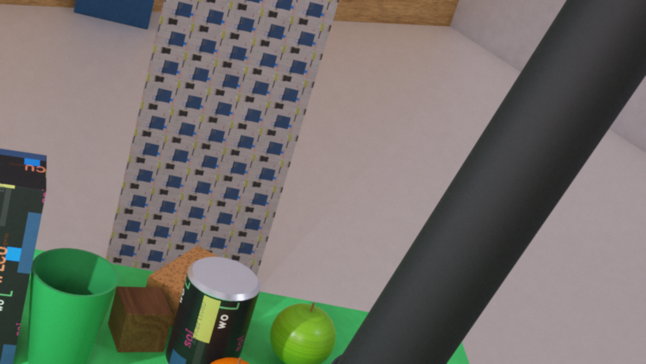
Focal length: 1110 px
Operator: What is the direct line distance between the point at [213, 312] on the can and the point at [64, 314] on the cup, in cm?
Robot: 14.2 centimetres
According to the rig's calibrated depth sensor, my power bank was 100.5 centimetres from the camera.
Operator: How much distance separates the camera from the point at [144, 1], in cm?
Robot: 422.3 centimetres
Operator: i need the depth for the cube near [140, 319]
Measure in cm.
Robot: 110.4 centimetres
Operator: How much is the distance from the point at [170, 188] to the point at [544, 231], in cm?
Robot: 150.6 centimetres
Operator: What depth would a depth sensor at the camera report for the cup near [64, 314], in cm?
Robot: 101.1 centimetres
